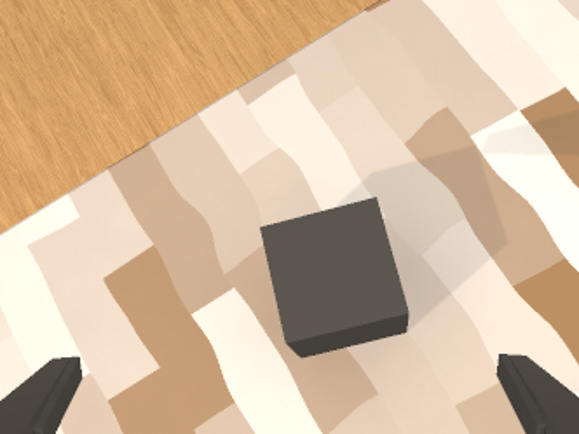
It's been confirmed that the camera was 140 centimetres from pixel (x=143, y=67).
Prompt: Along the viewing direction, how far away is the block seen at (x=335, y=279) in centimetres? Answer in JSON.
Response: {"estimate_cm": 22.2}

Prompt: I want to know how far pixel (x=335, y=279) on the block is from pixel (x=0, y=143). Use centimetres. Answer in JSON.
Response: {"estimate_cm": 132.5}

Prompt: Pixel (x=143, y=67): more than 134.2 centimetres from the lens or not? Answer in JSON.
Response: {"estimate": true}

